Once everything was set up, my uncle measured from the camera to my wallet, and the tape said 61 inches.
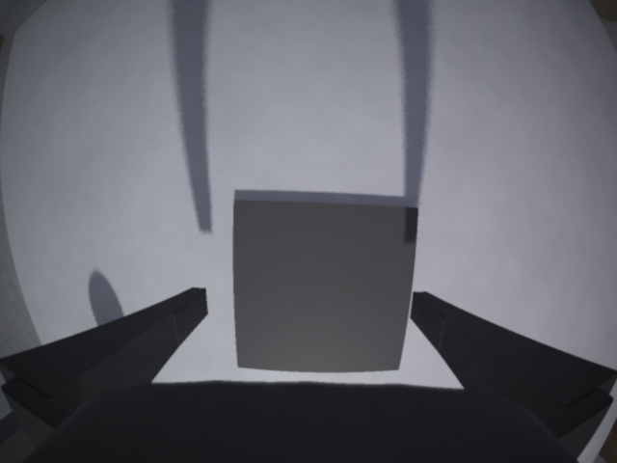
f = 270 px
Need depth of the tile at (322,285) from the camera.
~6 inches
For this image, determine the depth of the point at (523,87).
~5 inches
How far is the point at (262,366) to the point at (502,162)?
~8 inches
